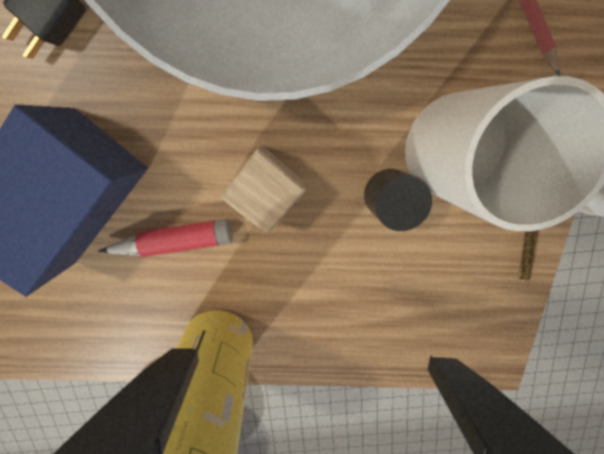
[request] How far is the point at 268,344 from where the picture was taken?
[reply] About 27 cm
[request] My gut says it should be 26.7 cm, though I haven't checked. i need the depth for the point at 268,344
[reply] About 27 cm
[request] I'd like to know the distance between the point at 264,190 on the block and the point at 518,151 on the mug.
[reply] About 15.5 cm
